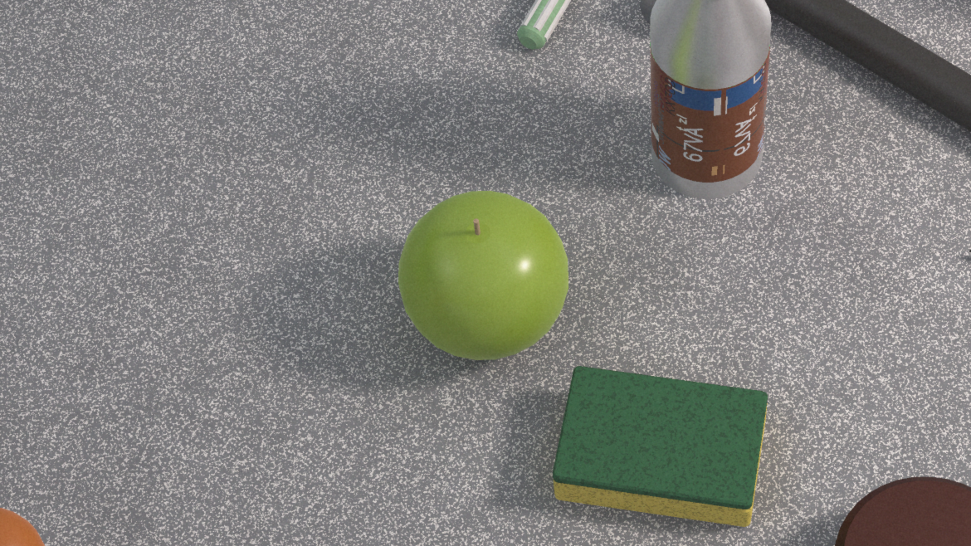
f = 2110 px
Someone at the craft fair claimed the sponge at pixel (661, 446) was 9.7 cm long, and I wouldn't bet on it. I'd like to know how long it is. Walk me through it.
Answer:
Depth ≈ 96.8 cm
Opposite edges: (561, 431), (760, 459)
Apparent size = √((760 − 561)² + (459 − 431)²) = 201 px
True size = depth × apparent size / focal length = 96.8 × 201 / 2110 = 9.2 cm
